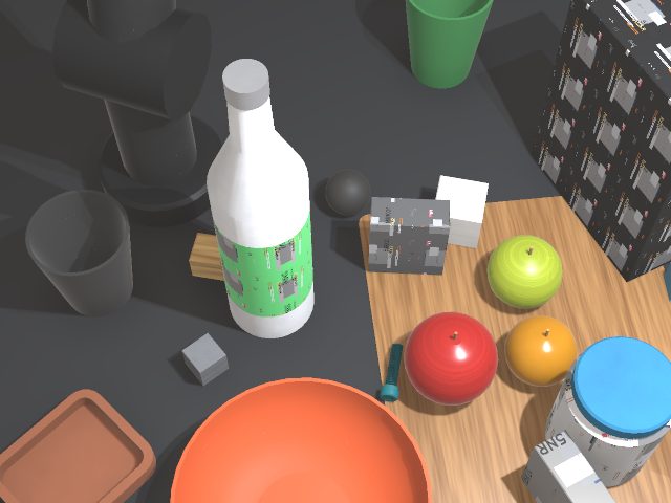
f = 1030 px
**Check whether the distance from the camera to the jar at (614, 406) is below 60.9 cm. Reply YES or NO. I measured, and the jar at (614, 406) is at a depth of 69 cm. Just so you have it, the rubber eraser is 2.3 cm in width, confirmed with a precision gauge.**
NO

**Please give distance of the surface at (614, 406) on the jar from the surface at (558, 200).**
roughly 26.2 cm

